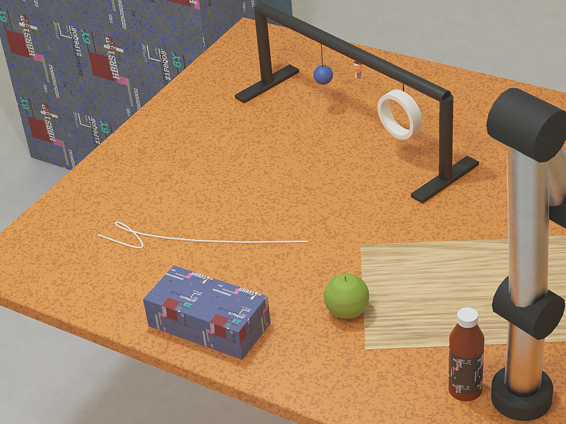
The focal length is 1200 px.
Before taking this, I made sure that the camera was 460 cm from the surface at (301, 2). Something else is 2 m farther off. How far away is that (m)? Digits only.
6.6
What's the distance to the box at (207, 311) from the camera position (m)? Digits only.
1.97
